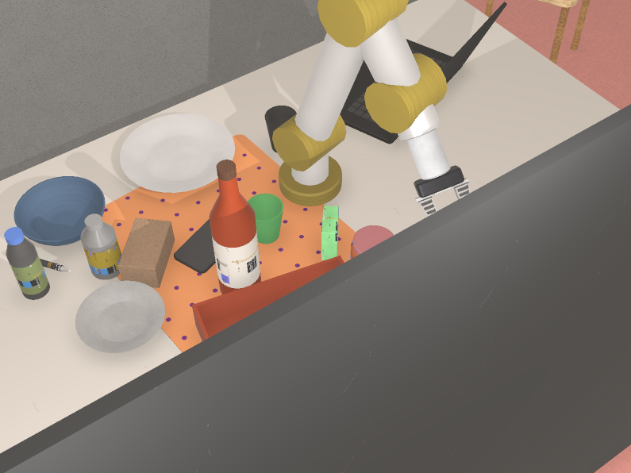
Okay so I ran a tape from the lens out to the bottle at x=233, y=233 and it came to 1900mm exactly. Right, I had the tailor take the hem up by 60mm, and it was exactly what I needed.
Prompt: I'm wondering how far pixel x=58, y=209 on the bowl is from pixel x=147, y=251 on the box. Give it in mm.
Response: about 346mm

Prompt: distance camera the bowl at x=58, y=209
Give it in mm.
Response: about 2285mm

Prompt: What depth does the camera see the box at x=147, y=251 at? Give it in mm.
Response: about 2098mm

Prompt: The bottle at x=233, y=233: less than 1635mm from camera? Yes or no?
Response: no

